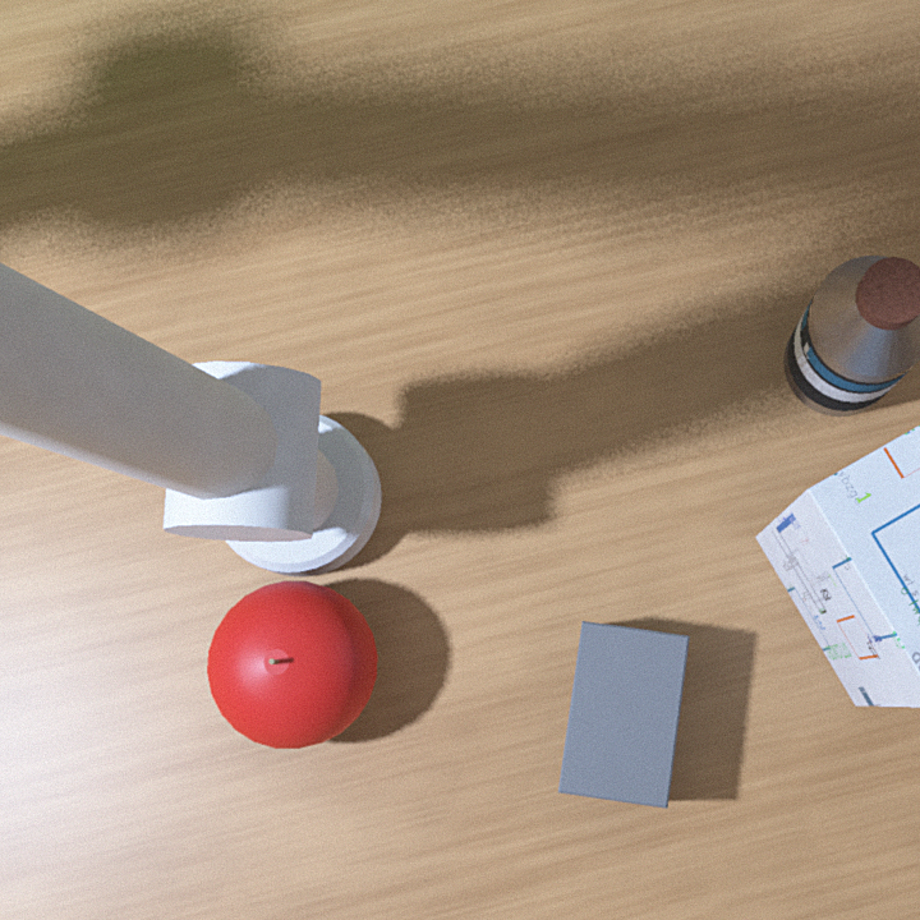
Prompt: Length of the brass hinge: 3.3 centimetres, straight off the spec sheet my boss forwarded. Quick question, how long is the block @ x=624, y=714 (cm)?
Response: The overall length of the block @ x=624, y=714 works out to 8.2 centimetres.

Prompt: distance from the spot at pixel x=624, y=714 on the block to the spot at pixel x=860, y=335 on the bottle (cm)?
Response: The distance from the spot at pixel x=624, y=714 on the block to the spot at pixel x=860, y=335 on the bottle is 21 centimetres.

